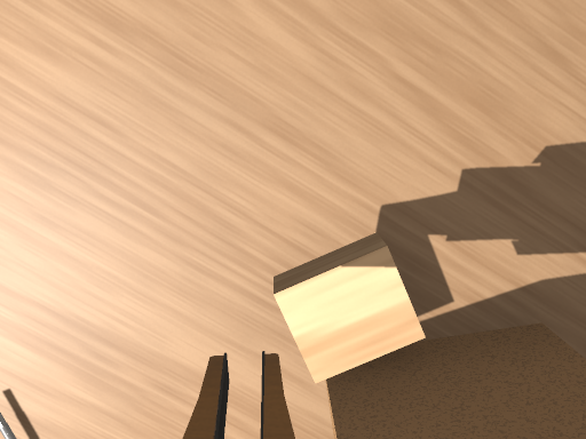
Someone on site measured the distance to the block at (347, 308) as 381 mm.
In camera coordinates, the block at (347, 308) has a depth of 381 mm.
